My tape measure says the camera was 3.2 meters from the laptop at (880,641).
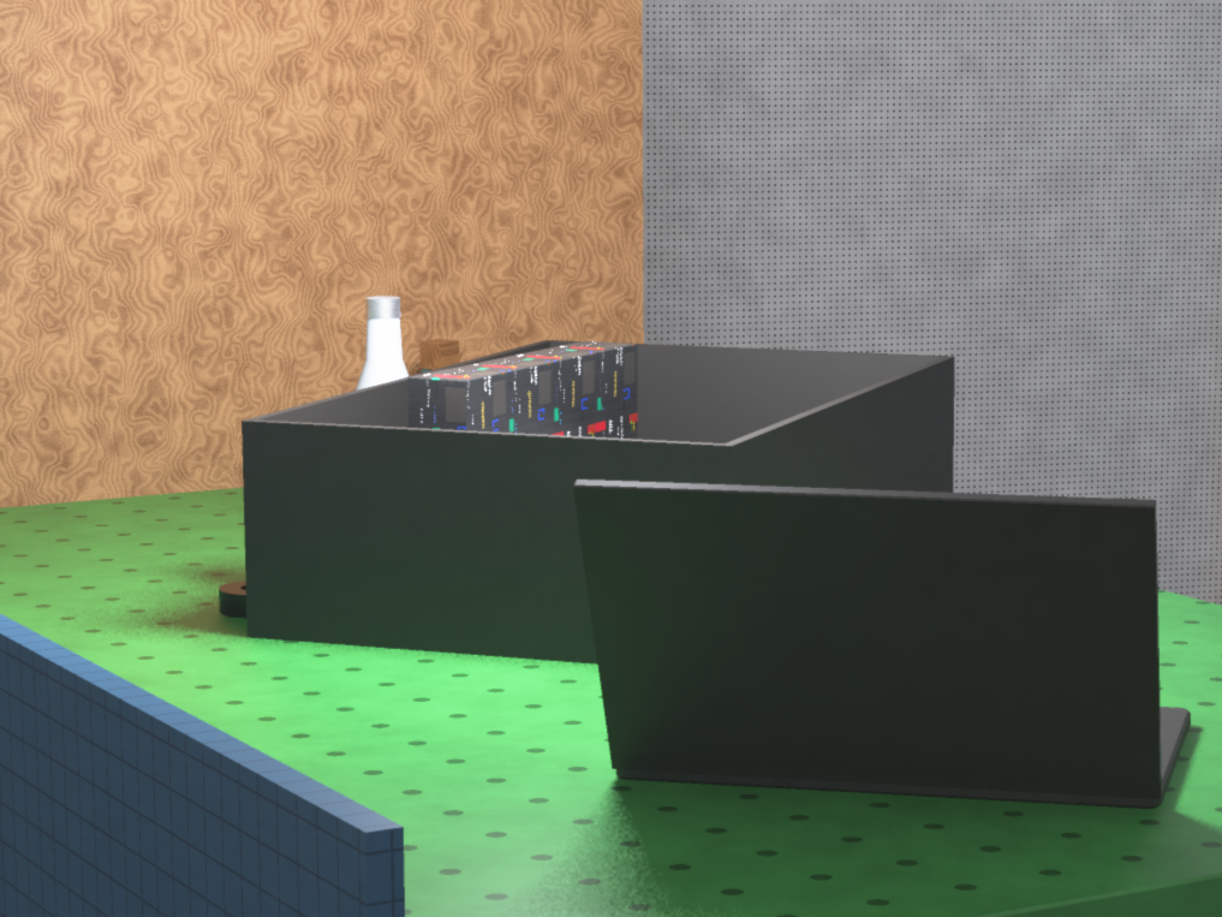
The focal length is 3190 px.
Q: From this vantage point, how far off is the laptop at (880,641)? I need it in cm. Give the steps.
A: Depth ≈ 320.0 cm, as given
So the depth is 320.0 cm.
